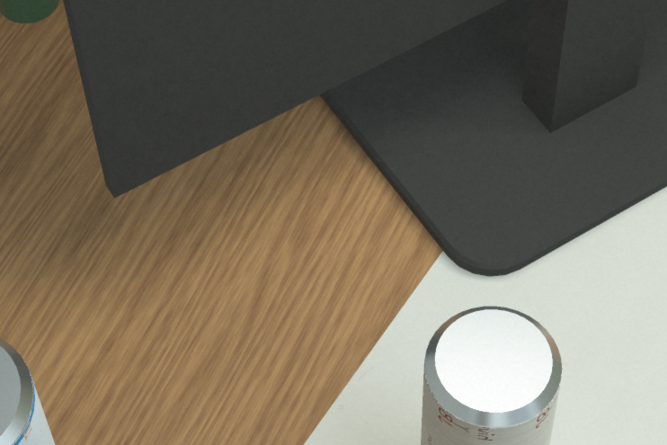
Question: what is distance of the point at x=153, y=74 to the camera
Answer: approximately 27.7 inches

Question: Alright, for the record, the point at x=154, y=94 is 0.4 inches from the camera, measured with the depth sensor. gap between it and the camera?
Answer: I think there's been a mix-up: it looks like 28.1 inches, not 0.4 inches.

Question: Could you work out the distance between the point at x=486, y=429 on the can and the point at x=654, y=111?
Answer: approximately 11.3 inches

